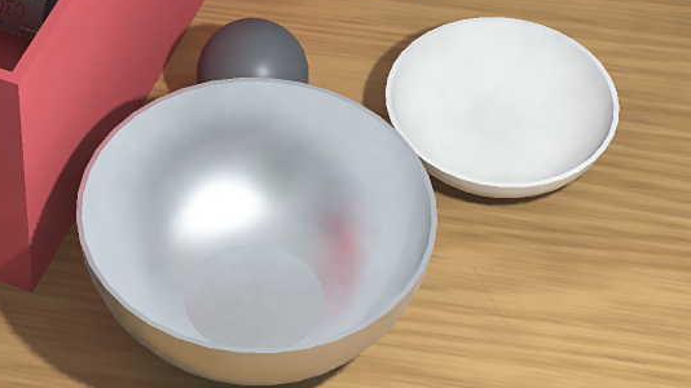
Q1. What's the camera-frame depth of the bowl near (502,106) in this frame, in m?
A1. That's 1.48 m.

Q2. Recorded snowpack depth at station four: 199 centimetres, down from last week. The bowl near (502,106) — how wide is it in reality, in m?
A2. Close to 0.13 m.

